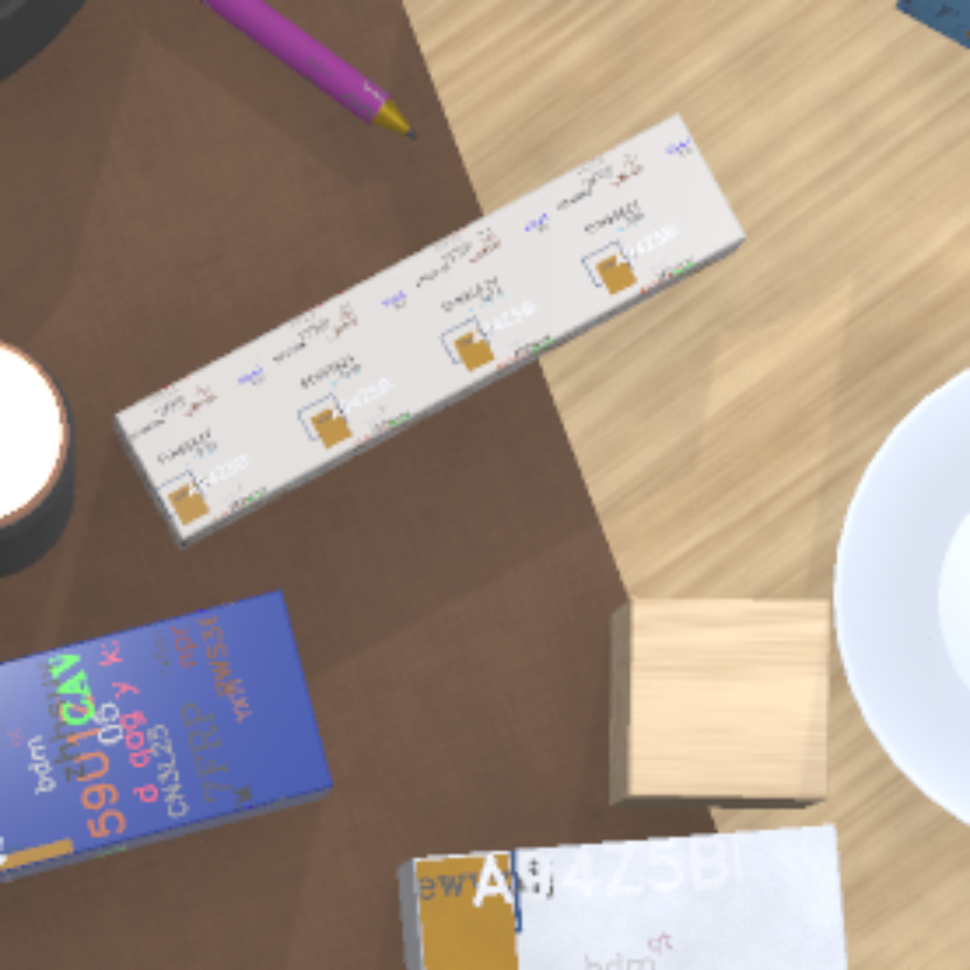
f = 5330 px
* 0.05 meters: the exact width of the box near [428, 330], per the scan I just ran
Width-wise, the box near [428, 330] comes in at 0.05 meters.
